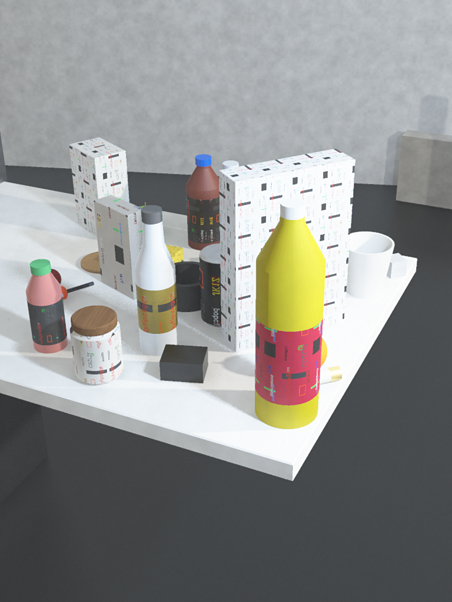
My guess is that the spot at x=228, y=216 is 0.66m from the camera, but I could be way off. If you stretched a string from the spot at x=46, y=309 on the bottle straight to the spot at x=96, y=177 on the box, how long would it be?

roughly 0.402m

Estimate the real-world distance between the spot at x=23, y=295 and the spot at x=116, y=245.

It's about 0.192m.

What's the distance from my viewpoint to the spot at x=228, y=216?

1.218m, roughly.

